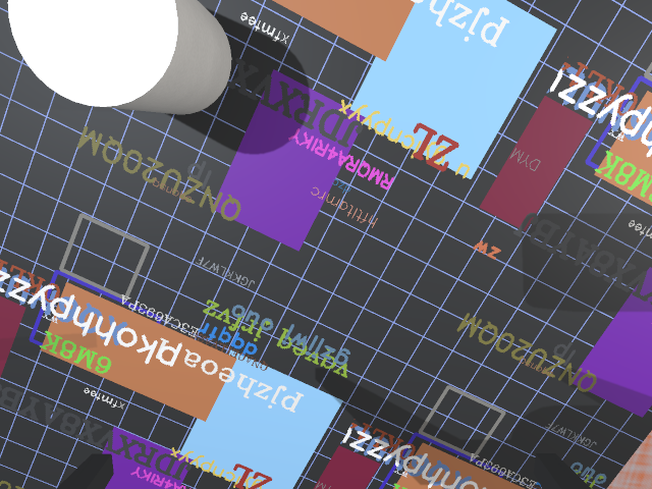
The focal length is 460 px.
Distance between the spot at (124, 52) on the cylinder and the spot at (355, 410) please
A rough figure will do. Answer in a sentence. The distance from the spot at (124, 52) on the cylinder to the spot at (355, 410) is 15cm.
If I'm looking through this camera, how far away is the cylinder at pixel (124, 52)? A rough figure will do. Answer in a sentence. Measured from the camera, the cylinder at pixel (124, 52) is 10cm away.
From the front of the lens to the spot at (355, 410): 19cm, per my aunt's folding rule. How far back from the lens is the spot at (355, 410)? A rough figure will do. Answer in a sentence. The z-distance from the camera to the spot at (355, 410) is 19cm.
